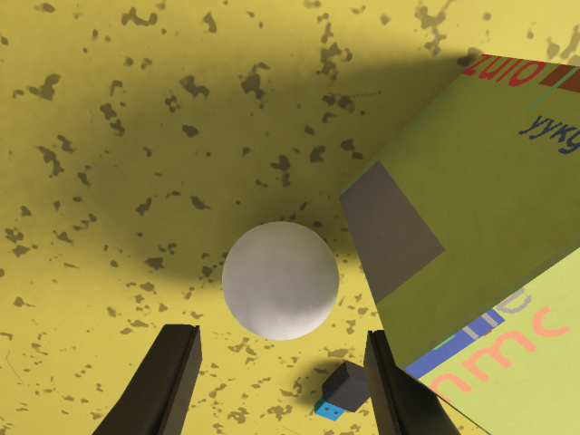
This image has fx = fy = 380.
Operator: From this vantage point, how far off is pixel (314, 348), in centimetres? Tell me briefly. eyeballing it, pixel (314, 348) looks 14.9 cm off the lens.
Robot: Maybe 17.2 cm.
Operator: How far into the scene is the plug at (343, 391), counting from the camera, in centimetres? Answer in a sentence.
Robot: I'd say 17.1 cm.
